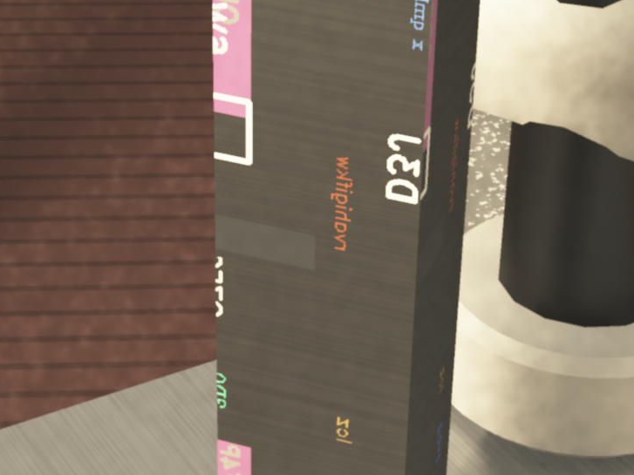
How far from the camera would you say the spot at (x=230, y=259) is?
I'd estimate 412 millimeters.
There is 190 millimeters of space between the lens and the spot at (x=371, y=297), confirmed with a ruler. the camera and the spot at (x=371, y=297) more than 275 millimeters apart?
No
